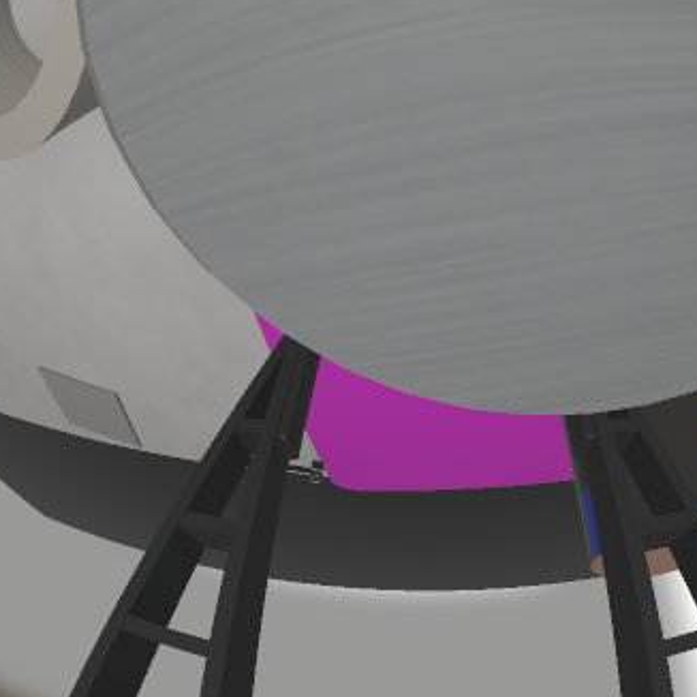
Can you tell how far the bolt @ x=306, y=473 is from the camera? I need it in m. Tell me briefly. The camera depth at the bolt @ x=306, y=473 is 0.295 metres.
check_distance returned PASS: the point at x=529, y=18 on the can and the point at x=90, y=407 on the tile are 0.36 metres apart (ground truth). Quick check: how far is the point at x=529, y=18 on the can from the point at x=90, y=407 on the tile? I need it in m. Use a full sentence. The point at x=529, y=18 on the can and the point at x=90, y=407 on the tile are 0.36 metres apart.
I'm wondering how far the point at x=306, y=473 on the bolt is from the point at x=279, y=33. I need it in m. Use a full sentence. The vector from the point at x=306, y=473 on the bolt to the point at x=279, y=33 has a length of 0.295 metres.
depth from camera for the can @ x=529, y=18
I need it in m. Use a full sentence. Seen from the camera, the can @ x=529, y=18 lies at a depth of 0.013 metres.
